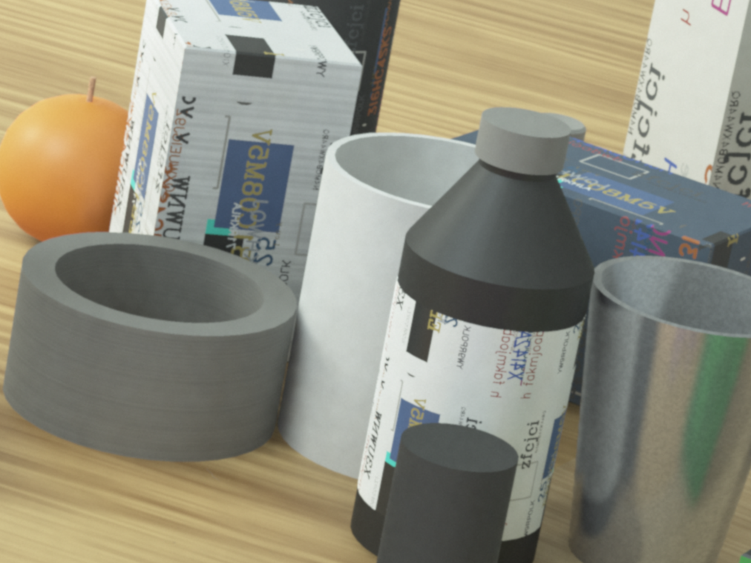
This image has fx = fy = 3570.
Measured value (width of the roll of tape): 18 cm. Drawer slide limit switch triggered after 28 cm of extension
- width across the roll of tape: 18 cm
